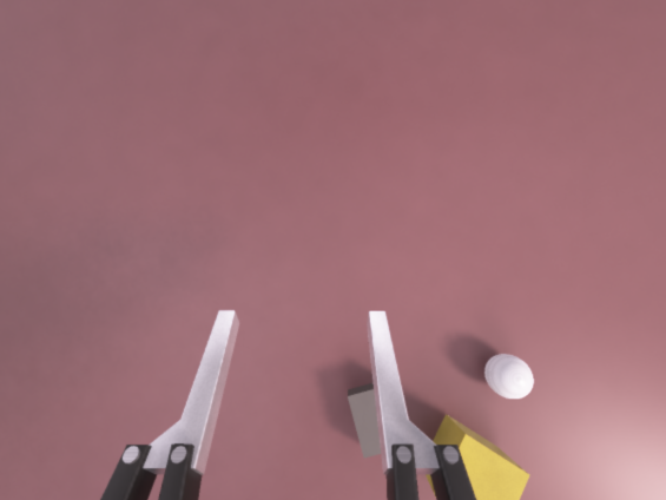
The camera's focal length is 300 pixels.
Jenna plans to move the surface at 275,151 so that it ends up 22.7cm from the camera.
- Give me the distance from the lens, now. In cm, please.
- Roughly 28cm.
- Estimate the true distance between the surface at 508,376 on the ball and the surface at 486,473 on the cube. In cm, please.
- Roughly 5.8cm.
